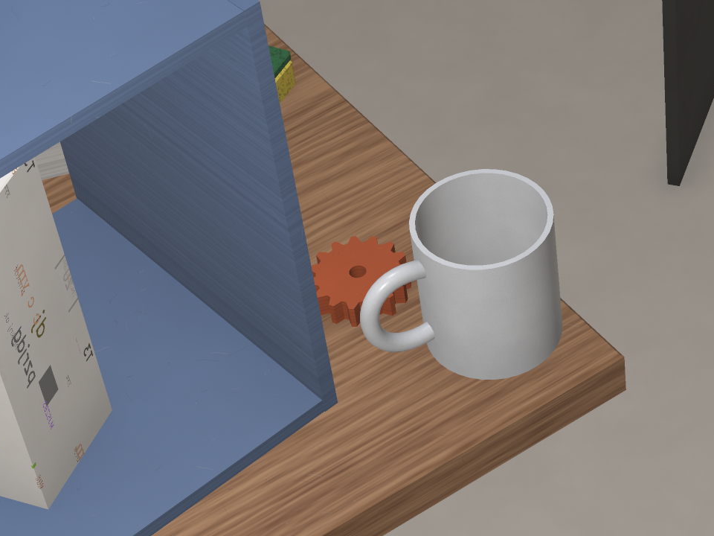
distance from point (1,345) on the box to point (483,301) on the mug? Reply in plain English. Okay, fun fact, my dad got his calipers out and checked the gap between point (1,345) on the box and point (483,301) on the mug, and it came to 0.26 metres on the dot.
0.26 metres
